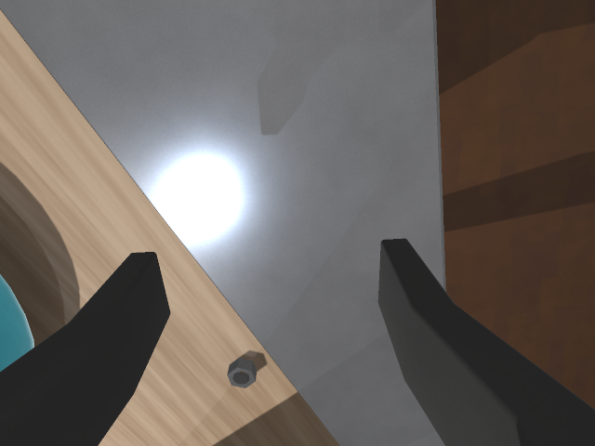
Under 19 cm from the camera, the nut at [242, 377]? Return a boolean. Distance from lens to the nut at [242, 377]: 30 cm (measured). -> False
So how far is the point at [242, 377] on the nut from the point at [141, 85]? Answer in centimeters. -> About 22 cm
